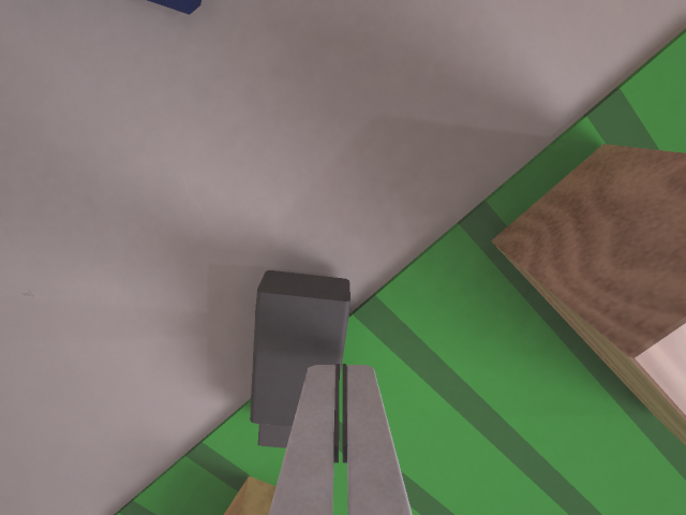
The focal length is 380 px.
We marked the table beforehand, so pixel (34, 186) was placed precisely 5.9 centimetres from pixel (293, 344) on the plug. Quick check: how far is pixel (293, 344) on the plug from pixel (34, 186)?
5.9 centimetres
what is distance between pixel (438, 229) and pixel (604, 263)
3.2 centimetres
